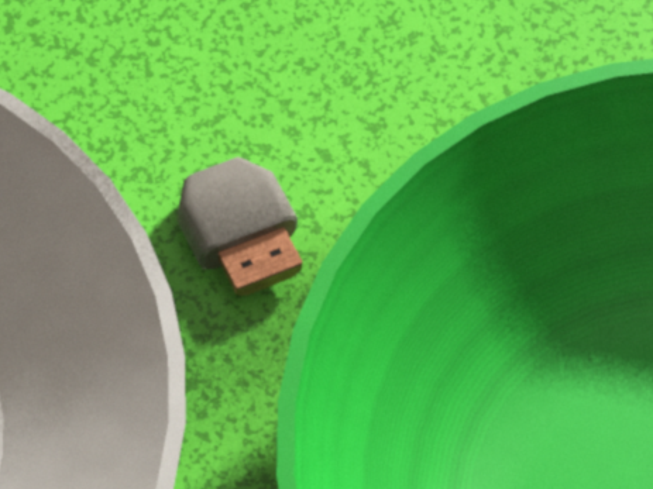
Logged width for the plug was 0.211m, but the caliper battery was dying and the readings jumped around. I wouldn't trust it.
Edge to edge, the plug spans 0.021m.
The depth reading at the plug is 0.438m.
